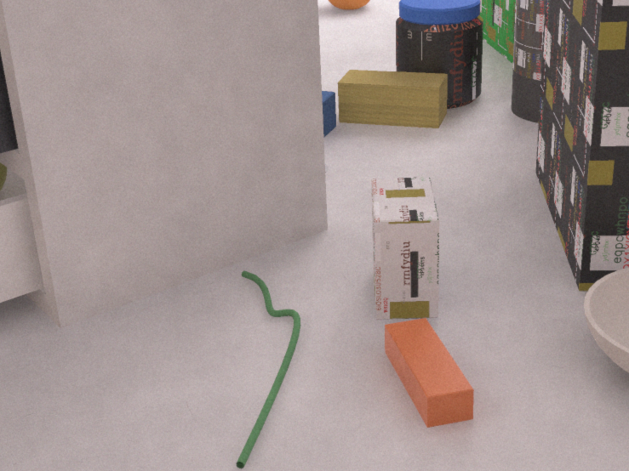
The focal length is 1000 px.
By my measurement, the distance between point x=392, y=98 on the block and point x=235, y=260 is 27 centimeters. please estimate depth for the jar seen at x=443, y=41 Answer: The camera is 84.8 centimeters from the jar seen at x=443, y=41.
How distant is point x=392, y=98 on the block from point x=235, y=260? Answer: The answer is 27 centimeters.
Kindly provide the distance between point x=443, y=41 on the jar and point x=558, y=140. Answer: I get 23.7 centimeters.
